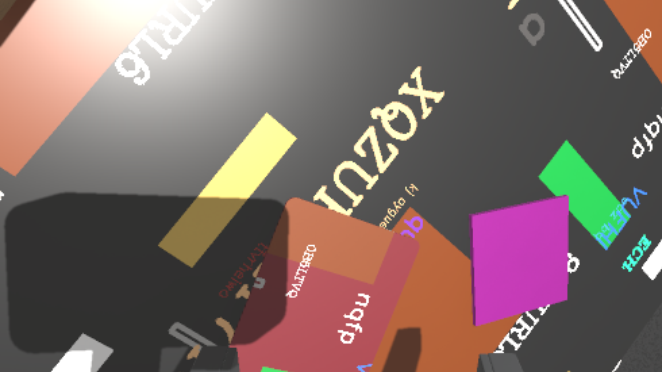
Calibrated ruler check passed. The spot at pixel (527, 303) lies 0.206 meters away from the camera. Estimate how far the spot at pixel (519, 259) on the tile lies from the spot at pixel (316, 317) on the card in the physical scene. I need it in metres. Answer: Straight line: 0.085 meters.
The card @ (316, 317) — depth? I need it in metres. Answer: The camera is 0.177 meters from the card @ (316, 317).
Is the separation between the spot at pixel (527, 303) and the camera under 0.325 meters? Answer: Yes
